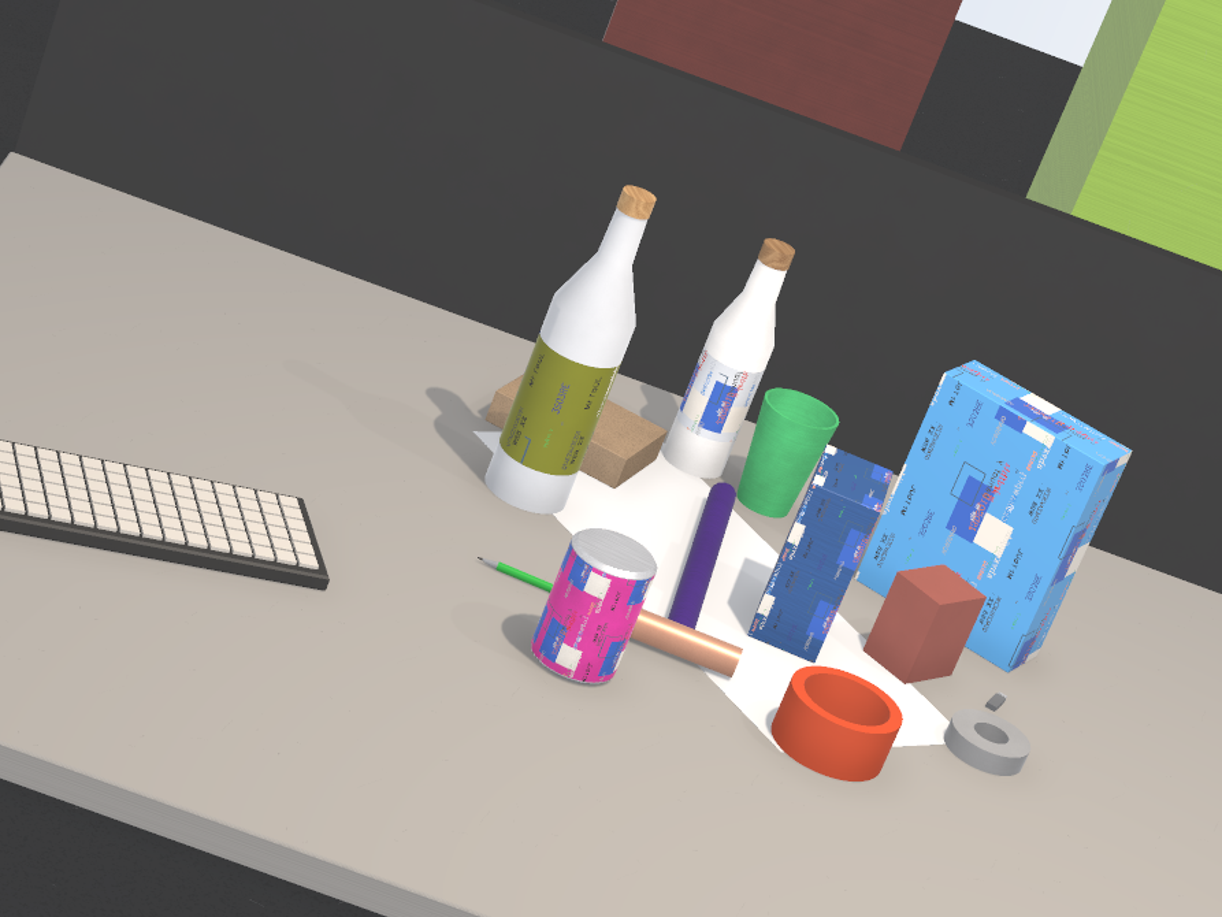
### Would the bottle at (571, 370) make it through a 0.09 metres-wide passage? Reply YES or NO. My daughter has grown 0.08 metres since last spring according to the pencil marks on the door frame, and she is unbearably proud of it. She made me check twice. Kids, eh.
YES

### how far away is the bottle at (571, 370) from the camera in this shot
~3.25 metres

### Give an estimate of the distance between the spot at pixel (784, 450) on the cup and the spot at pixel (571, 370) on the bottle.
~0.28 metres

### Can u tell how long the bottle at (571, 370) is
~0.31 metres

